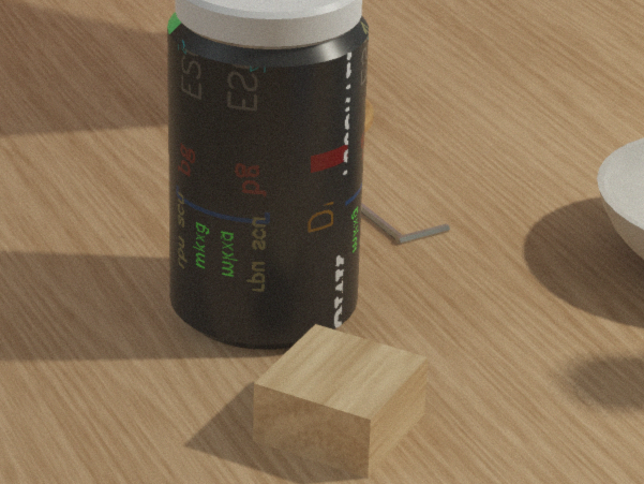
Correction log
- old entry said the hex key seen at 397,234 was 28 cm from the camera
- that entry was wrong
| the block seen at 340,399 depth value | 74 cm |
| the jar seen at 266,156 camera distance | 77 cm |
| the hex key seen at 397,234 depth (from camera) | 90 cm |
